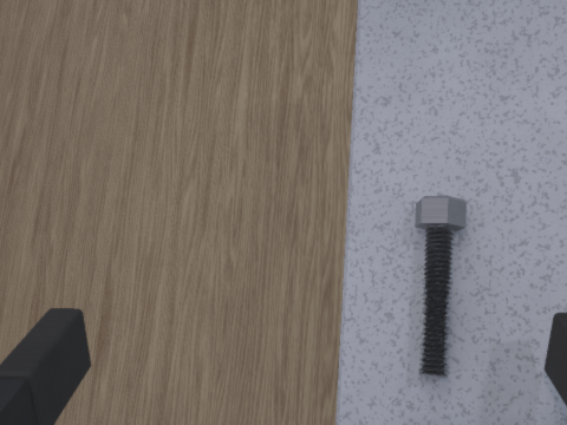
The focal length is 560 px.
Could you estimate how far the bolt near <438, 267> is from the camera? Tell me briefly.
The range from the camera to the bolt near <438, 267> is 14.9 centimetres.
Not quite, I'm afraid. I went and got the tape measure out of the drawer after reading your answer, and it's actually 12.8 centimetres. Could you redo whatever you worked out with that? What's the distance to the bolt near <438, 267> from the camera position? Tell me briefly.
The bolt near <438, 267> has a depth from the camera of 12.8 centimetres.
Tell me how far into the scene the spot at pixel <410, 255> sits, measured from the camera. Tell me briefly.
The distance from the camera to the spot at pixel <410, 255> is 14 centimetres.
